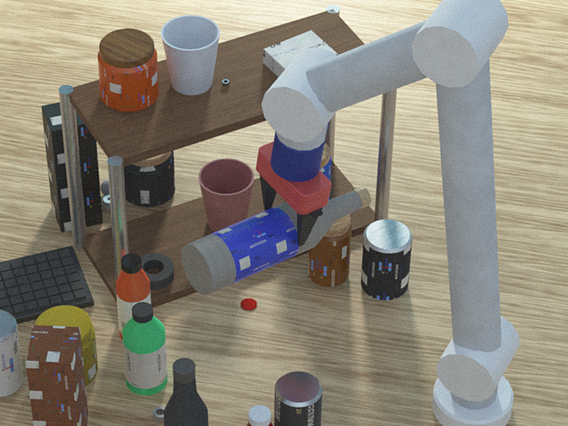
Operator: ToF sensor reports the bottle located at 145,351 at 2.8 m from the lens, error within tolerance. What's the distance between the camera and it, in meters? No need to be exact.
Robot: That's 2.8 m.
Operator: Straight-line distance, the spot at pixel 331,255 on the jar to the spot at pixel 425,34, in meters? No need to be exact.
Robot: 0.7 m
